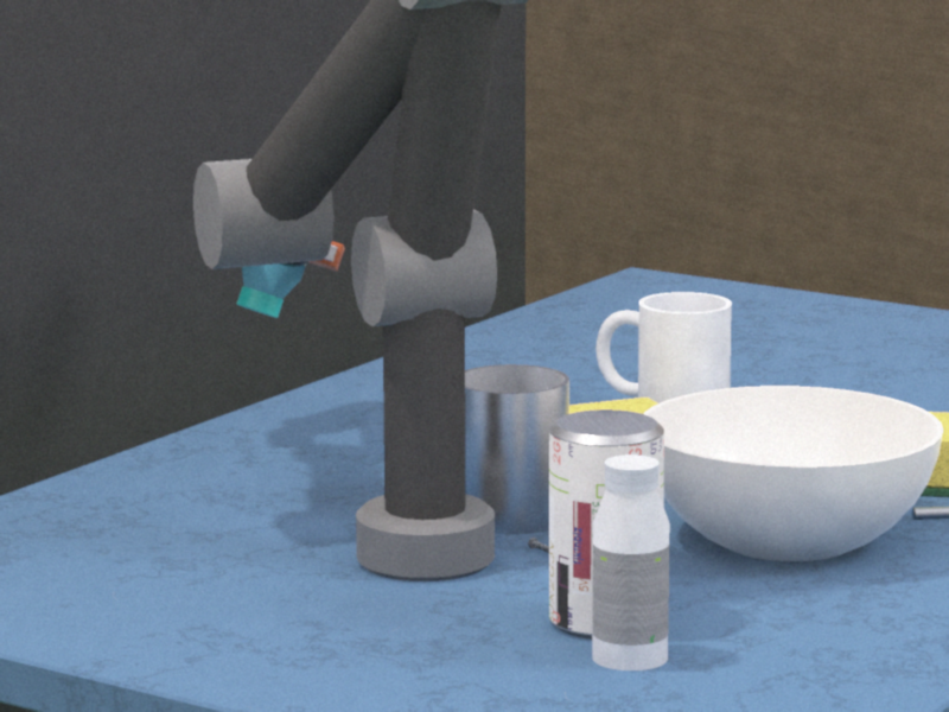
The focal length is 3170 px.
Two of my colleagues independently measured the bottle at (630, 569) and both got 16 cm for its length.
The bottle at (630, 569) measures 6 cm across.
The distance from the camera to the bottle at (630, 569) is 235 cm.
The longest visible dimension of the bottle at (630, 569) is 16 cm.
